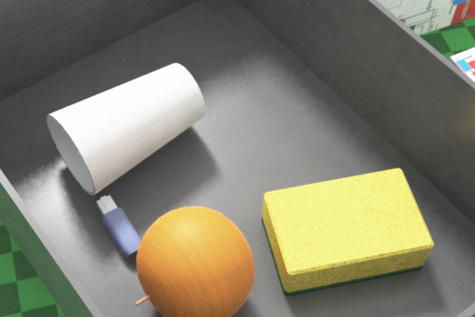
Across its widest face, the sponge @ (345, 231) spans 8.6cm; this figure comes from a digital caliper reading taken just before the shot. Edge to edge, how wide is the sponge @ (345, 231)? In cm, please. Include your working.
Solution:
Real span ≈ 8.6 cm, as given
There's nothing to calculate: the width is 8.6 cm.
